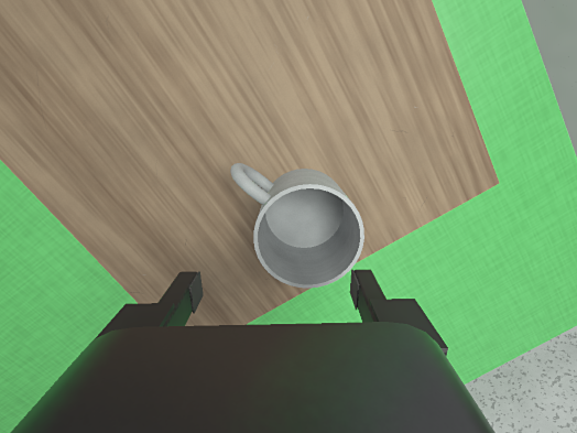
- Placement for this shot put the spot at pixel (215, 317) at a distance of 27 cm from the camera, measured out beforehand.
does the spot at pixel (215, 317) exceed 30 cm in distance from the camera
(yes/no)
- no
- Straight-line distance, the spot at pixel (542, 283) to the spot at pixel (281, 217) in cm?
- 25 cm
